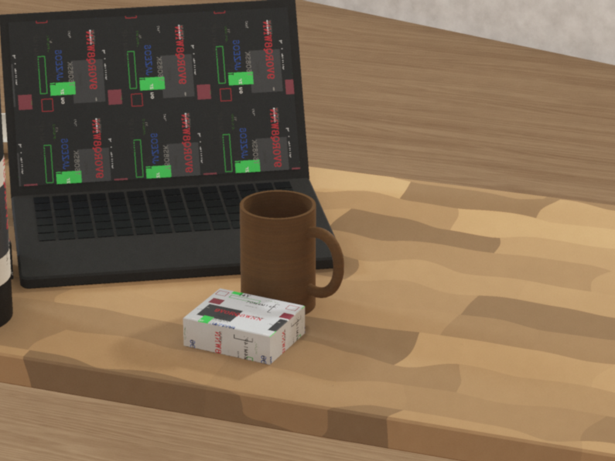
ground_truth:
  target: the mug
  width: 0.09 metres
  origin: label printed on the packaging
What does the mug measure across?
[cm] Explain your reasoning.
Physical span = 9.0 cm (your figure)
No estimate is needed, so the answer is 9.0 cm.
